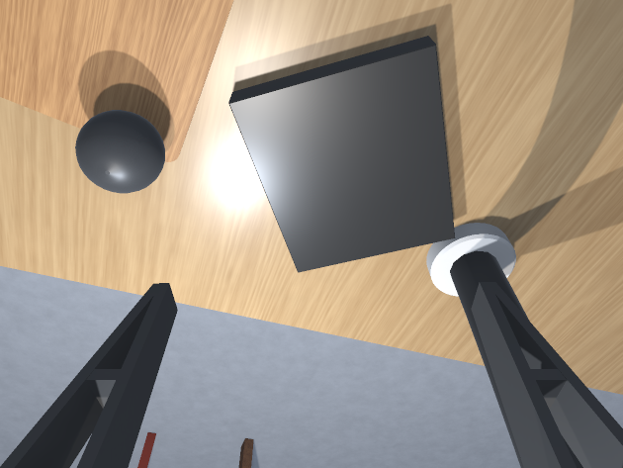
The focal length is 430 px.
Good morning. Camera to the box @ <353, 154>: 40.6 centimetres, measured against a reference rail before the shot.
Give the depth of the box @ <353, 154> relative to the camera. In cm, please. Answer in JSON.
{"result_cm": 40.6}
